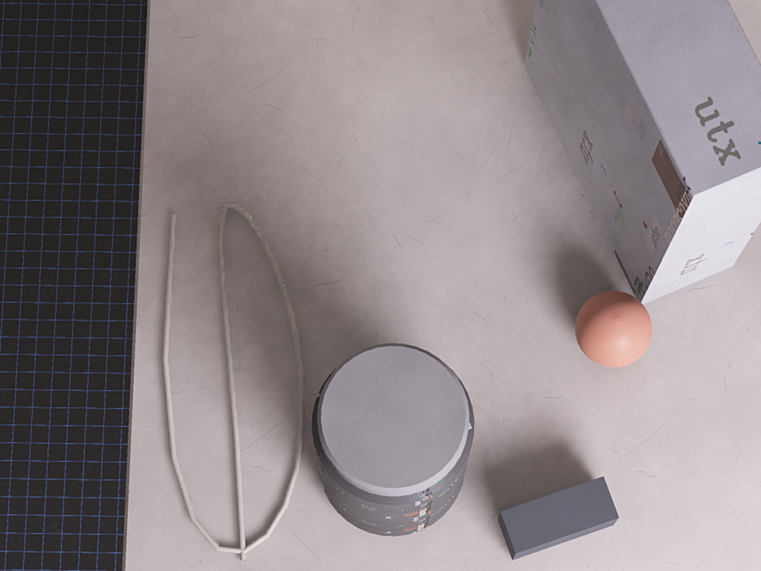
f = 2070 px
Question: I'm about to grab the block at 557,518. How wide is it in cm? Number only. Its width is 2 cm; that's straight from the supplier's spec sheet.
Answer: 2

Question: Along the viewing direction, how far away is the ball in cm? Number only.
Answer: 84.7

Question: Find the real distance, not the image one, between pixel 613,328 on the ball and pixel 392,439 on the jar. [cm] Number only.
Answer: 13.1

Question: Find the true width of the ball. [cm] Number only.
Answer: 3.1

